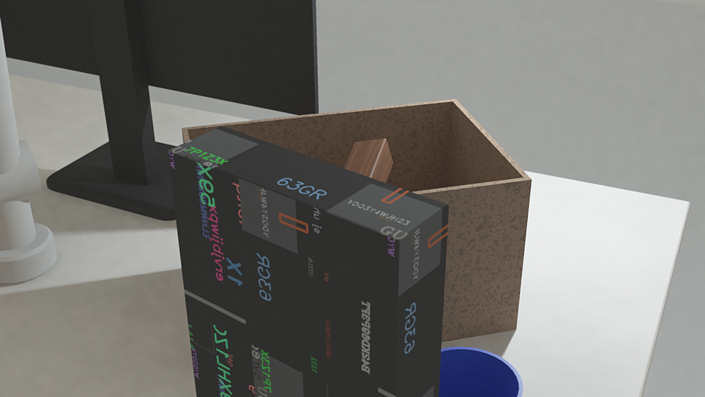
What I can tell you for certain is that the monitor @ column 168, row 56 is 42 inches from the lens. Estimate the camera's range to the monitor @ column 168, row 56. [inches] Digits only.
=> 42
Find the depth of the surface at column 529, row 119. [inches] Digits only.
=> 136.5
